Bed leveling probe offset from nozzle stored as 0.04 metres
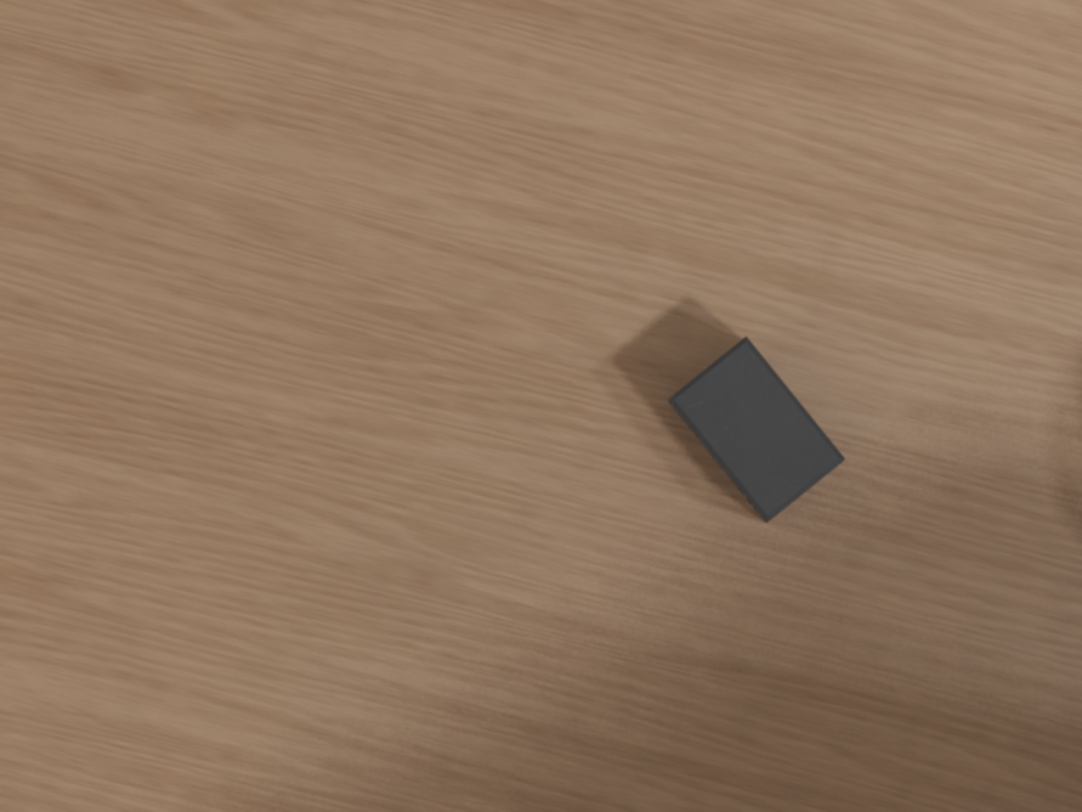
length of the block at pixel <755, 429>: 0.04 metres.
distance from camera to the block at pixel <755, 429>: 1.37 metres.
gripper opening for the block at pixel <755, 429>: 0.03 metres.
